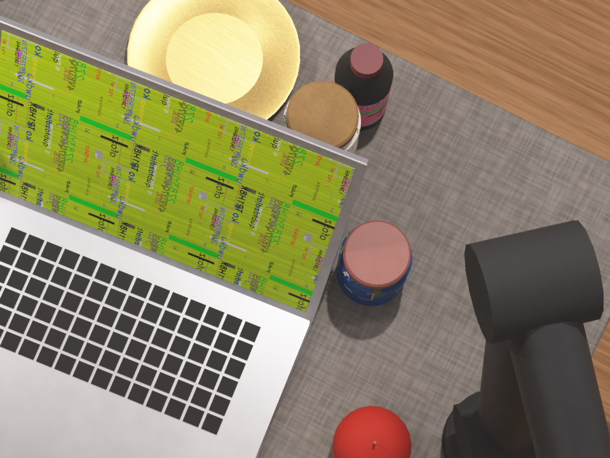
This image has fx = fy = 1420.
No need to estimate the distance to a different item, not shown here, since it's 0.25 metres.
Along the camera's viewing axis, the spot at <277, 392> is 1.35 metres out.
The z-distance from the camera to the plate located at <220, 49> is 1.44 metres.
